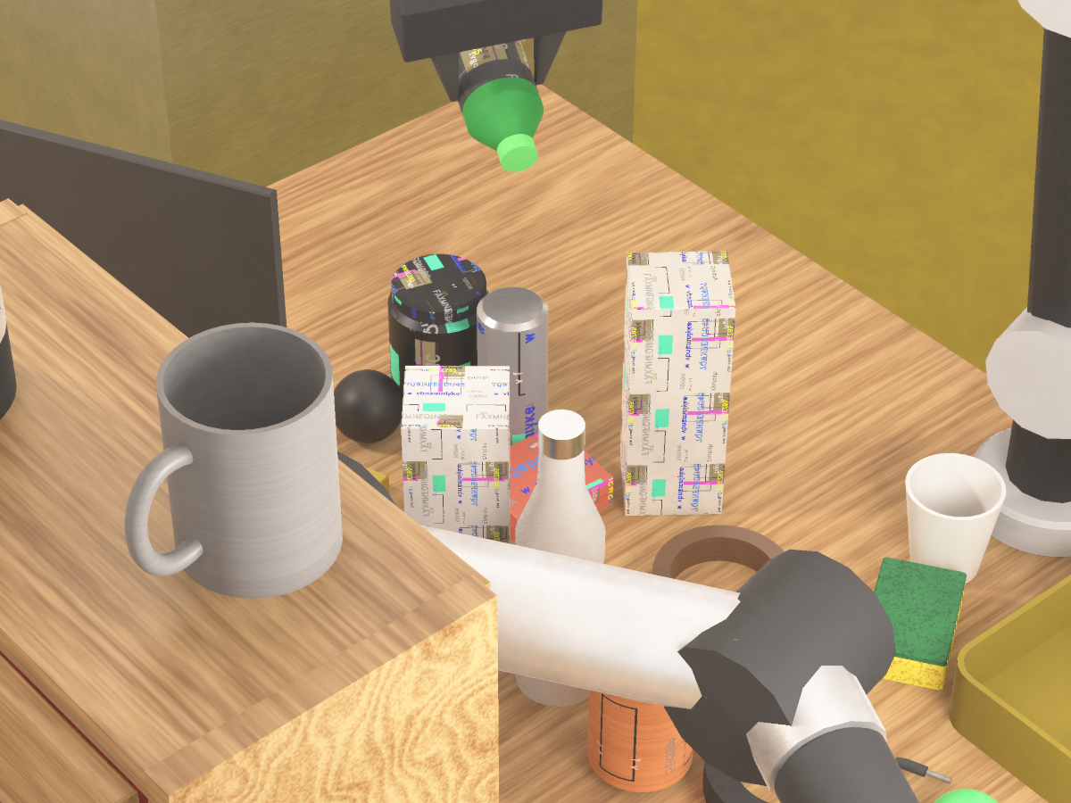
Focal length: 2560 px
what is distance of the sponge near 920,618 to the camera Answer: 1.79 m.
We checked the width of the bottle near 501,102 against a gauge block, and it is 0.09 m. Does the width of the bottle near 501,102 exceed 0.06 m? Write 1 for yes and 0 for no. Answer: 1
